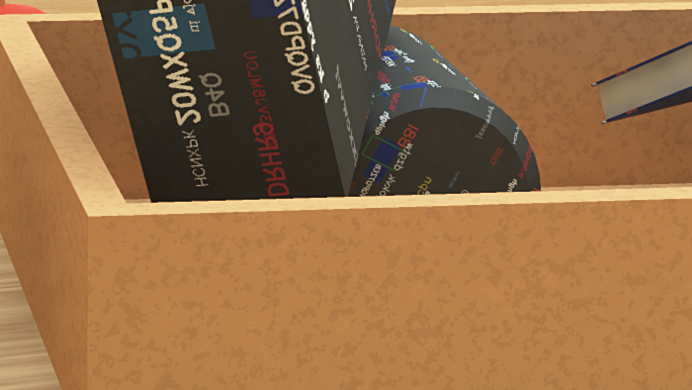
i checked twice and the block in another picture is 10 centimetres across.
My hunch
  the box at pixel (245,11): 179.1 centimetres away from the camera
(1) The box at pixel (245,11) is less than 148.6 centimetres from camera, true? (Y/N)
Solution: Y
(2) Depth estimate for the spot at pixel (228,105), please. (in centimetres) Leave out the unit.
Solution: 103.4
